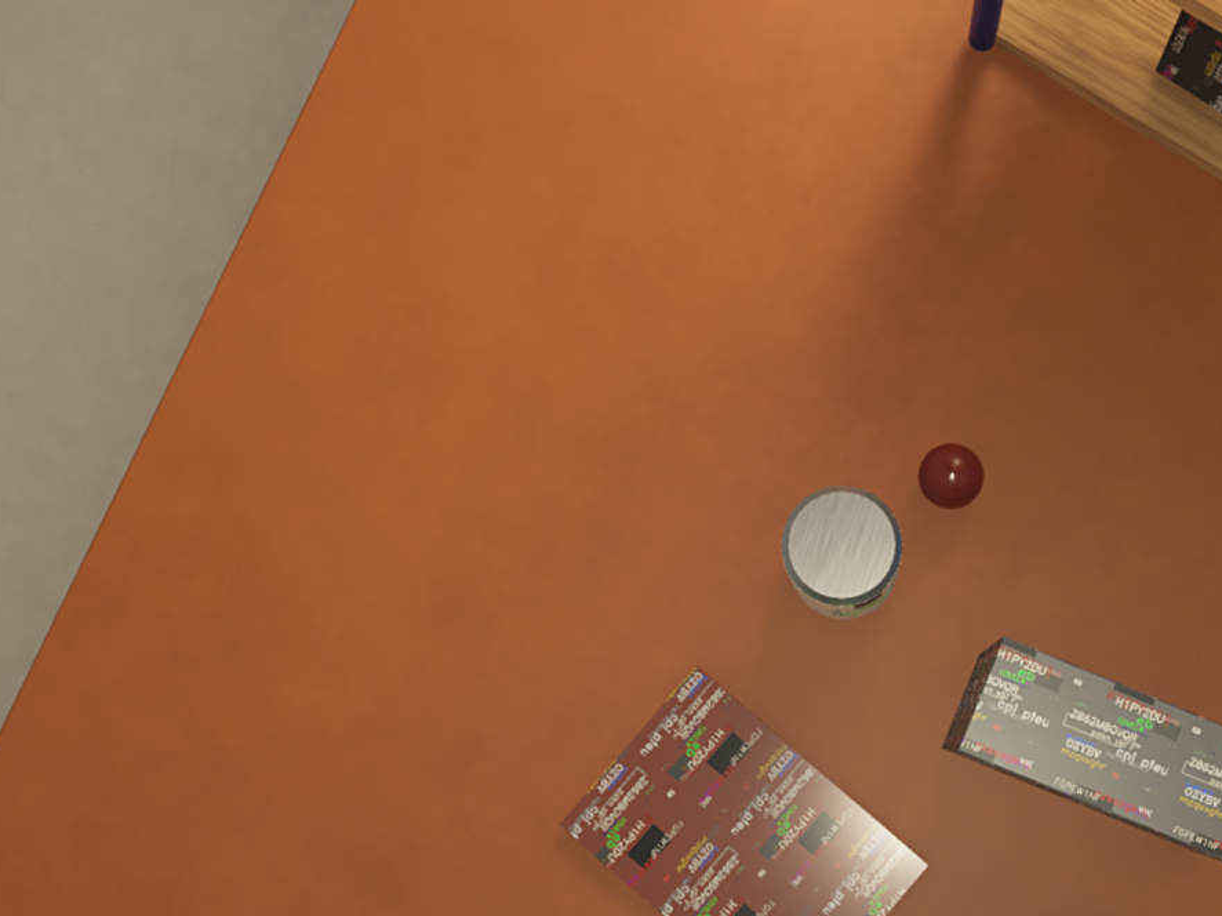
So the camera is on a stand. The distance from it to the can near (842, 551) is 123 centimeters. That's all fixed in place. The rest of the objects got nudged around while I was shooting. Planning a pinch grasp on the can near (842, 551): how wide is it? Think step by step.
Depth = 123.0 cm (given)
Edges: (782, 552), (901, 552)
Size in pixels = 901 - 782 = 119 px
Focal length ≈ 1850 px
True size = depth * size in pixels / focal length = 123.0 * 119 / 1850 = 7.9 cm
